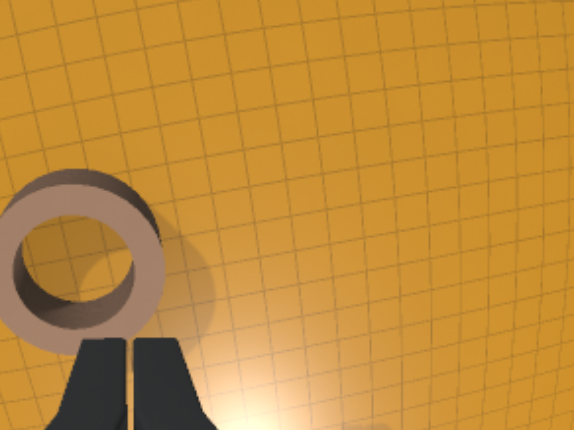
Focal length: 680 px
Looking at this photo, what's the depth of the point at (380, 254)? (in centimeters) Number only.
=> 20.7
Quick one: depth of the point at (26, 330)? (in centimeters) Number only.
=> 16.8
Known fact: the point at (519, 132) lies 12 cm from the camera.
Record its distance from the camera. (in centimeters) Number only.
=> 12
